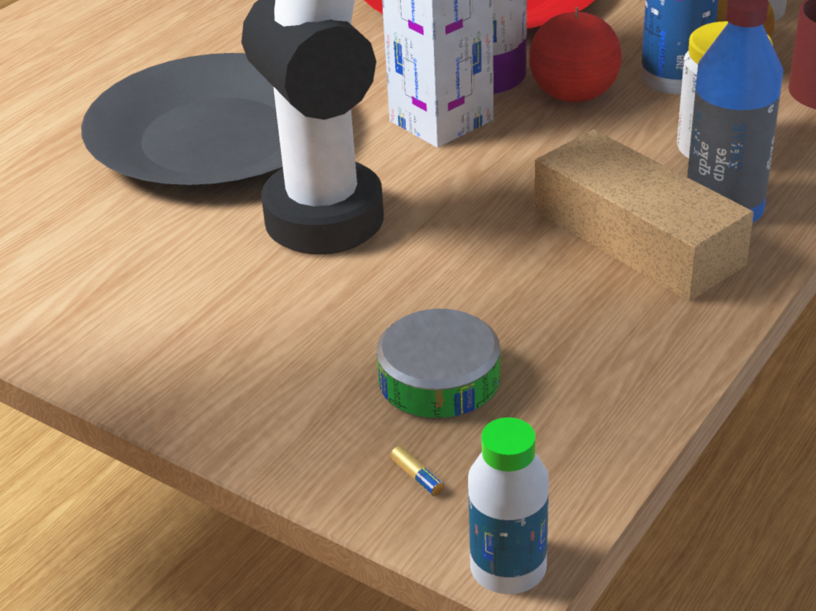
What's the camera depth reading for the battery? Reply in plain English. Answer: The camera sees the battery at a depth of 35 in.
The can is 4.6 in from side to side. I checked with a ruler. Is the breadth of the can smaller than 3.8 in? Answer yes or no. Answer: no
